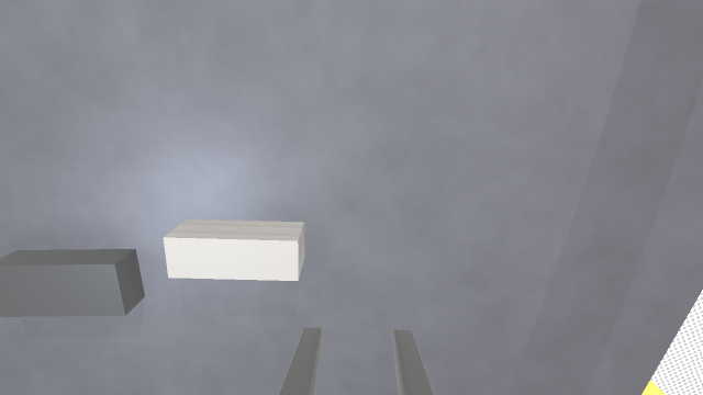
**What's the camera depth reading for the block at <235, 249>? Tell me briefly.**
It's about 289 millimeters away.

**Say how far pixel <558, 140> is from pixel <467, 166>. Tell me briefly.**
My estimate is 82 millimeters.

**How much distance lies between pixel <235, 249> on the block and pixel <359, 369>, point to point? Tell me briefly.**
It's about 196 millimeters.

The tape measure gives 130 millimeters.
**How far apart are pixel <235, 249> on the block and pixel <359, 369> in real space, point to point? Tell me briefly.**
130 millimeters

